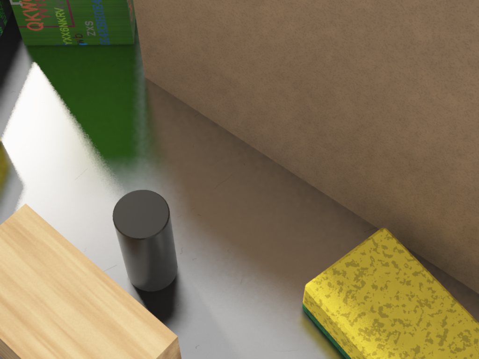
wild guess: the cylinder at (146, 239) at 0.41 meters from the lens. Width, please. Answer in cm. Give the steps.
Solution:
Distance ≈ 46.0 cm
Edge pixels: (120, 247), (172, 233)
Span in the image = √((172 − 120)² + (247 − 233)²) = 54 px
Focal length ≈ 890 px
Actual span = distance × span in the image / focal length = 46.0 × 54 / 890 = 2.8 cm
